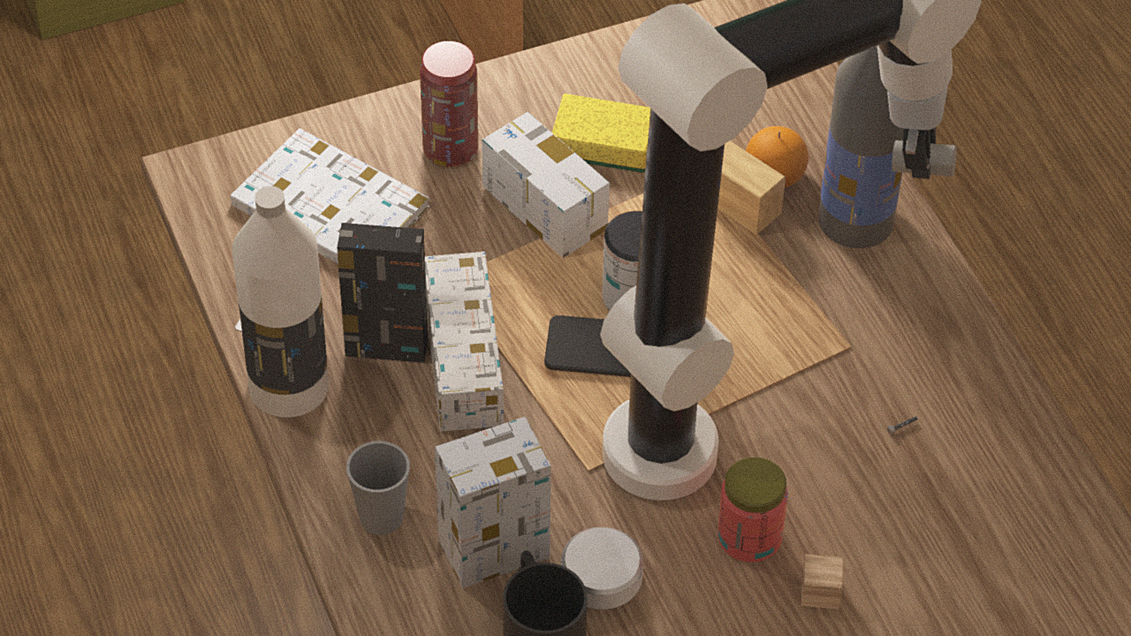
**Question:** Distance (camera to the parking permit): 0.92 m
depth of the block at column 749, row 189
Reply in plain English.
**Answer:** Looks like 3.18 m.

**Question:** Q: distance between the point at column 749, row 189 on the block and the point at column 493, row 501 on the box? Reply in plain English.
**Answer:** Around 0.57 m.

